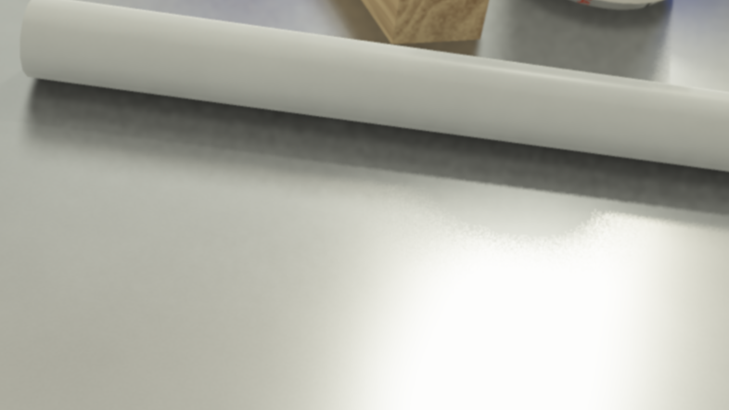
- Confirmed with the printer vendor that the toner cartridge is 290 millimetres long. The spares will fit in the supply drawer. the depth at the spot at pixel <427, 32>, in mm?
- 352 millimetres.
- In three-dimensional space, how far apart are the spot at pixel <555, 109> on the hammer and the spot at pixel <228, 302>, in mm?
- 117 millimetres.
